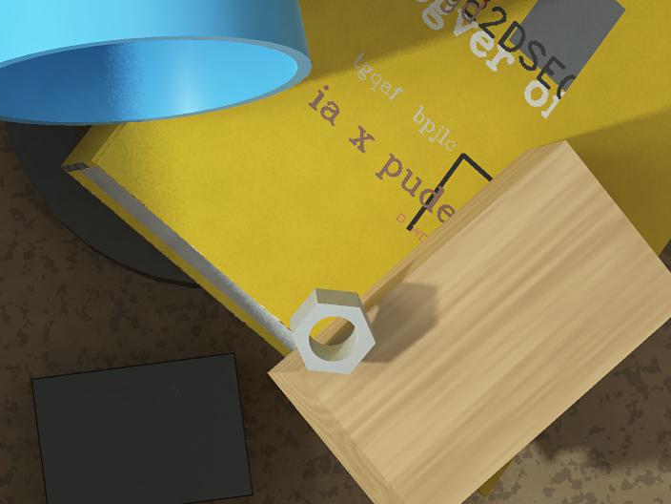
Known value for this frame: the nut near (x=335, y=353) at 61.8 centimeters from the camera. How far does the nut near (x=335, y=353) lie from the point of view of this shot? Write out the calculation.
Depth = 61.8 cm, as given
So the depth is 61.8 cm.
